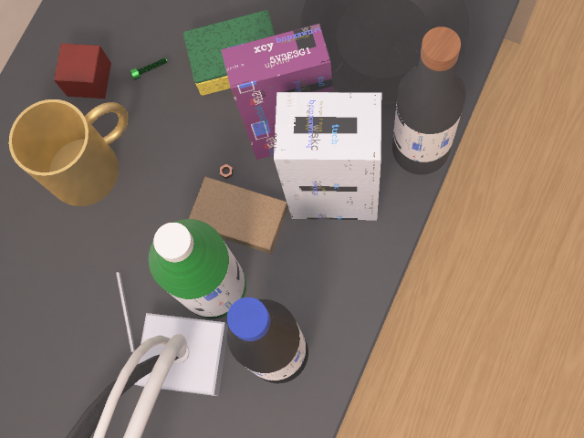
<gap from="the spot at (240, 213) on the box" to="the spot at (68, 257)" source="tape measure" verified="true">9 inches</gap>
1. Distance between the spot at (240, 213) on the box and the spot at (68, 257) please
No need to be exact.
9 inches
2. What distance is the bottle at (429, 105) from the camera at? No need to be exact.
33 inches
